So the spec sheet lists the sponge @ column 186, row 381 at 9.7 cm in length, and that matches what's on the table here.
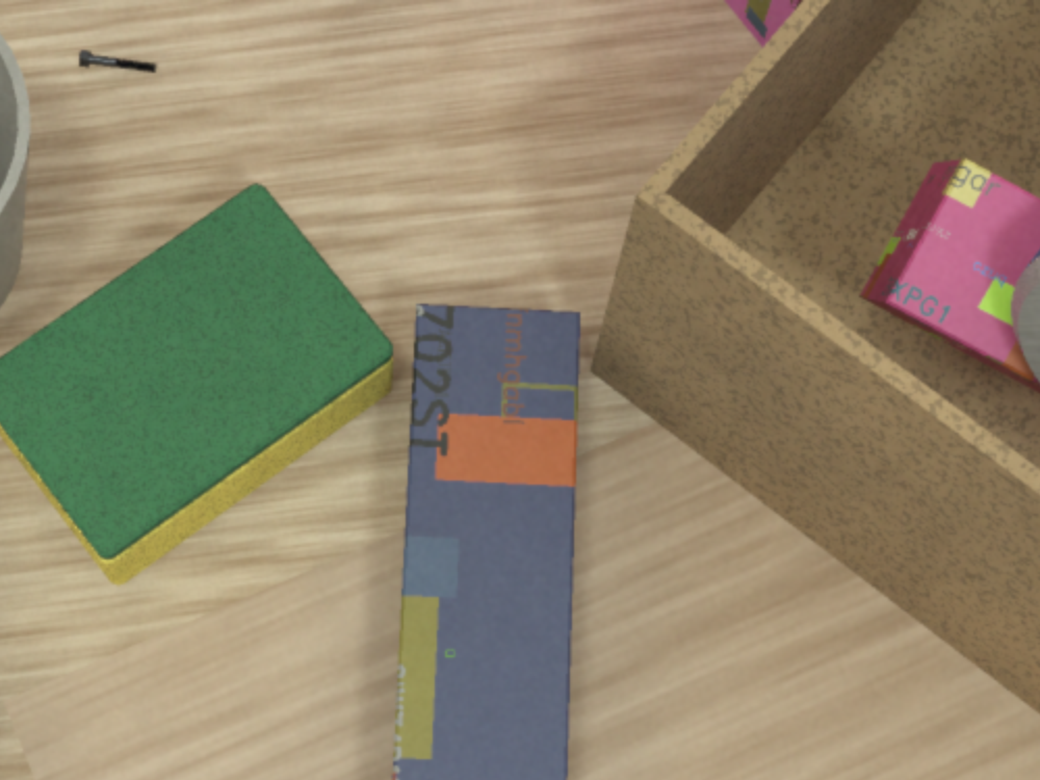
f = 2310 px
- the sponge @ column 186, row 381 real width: 6.8 cm.
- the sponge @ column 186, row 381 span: 9.7 cm.
